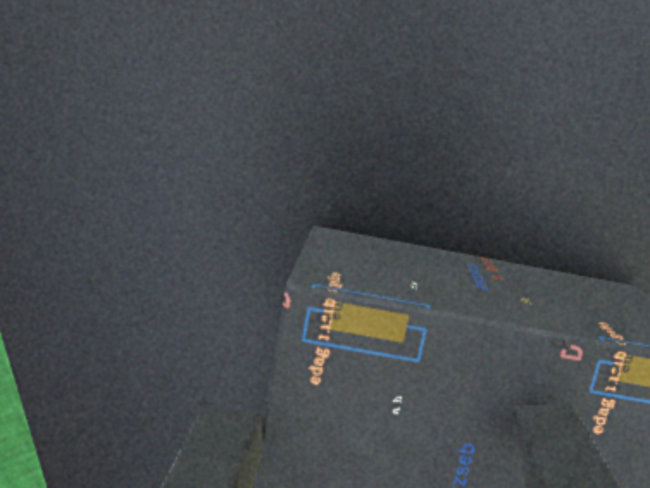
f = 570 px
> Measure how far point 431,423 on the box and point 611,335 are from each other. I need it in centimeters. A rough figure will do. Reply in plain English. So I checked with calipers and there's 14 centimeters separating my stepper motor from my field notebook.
Roughly 4 centimeters.
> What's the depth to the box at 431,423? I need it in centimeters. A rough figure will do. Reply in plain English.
The box at 431,423 sits about 11 centimeters away.
